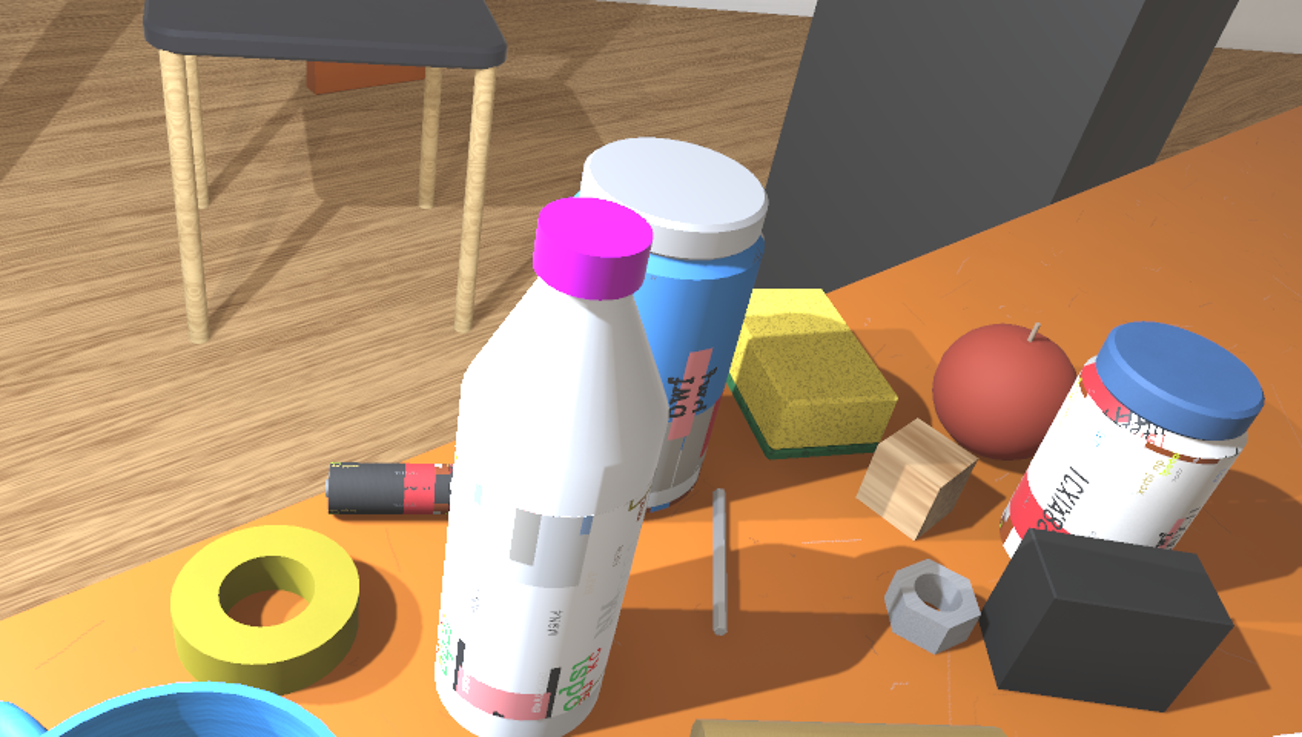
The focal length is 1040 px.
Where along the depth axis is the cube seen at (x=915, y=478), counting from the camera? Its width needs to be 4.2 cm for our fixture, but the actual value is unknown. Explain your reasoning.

Physical size ≈ 4.6 cm
Edge pixels: (875, 451), (954, 505)
Size in the image = √((954 - 875)² + (505 - 451)²) = 96 px
Distance = focal length · physical size / size in the image = 1040 · 4.6 / 96 = 49.8 cm
